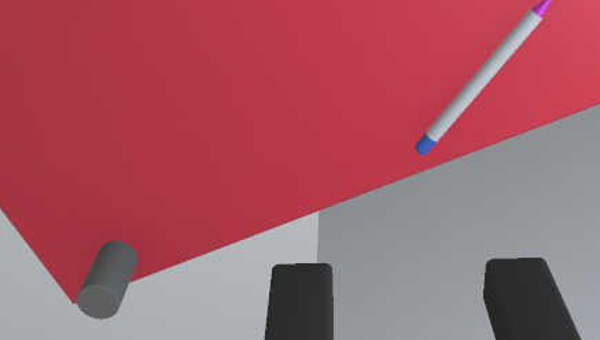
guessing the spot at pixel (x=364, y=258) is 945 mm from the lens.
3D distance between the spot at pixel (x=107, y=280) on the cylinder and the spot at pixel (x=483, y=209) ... 669 mm
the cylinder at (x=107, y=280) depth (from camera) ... 409 mm
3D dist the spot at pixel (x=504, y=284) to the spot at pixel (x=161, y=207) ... 345 mm
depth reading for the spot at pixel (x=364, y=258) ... 1010 mm
